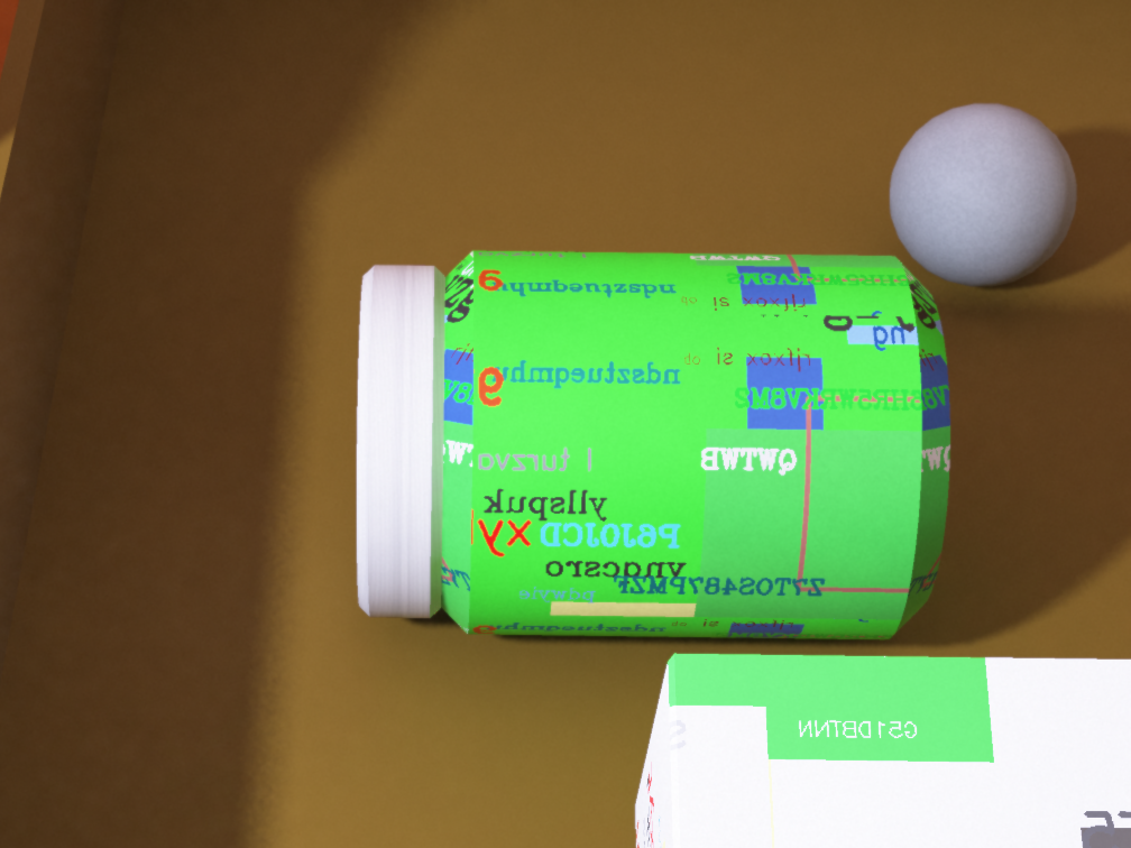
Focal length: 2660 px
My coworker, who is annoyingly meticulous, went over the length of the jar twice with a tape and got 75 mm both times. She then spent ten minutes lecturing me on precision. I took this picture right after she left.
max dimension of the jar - 75 mm
